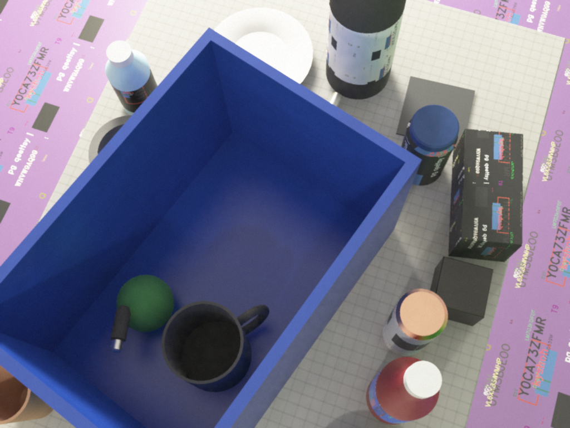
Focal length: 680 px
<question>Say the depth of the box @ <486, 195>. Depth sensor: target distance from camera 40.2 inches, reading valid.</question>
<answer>40.2 inches</answer>
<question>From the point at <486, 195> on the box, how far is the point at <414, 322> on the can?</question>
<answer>Around 10 inches</answer>
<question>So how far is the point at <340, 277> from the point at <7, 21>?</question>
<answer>Around 73.5 inches</answer>
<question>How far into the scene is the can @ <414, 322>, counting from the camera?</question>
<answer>Around 34.9 inches</answer>
